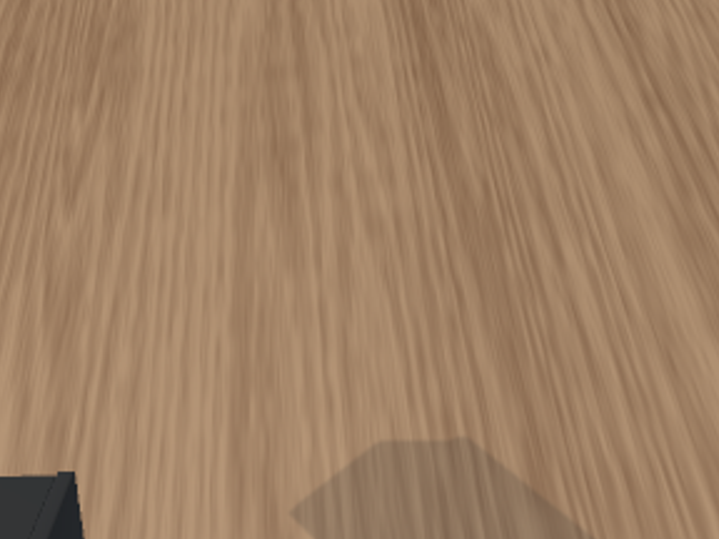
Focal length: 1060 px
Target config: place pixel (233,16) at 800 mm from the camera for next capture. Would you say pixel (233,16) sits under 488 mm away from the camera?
Yes.
